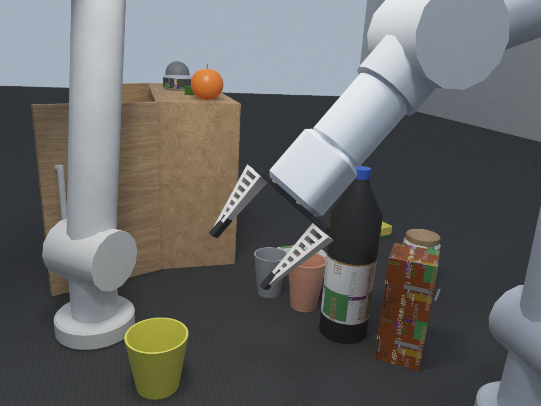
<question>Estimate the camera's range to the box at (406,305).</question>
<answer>Around 74.4 cm.</answer>
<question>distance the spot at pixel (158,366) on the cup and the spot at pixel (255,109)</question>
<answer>Around 348 cm.</answer>
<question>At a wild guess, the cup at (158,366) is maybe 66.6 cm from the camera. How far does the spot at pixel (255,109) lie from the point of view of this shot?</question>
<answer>Around 397.2 cm.</answer>
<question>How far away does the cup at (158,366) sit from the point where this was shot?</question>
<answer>Around 64.7 cm.</answer>
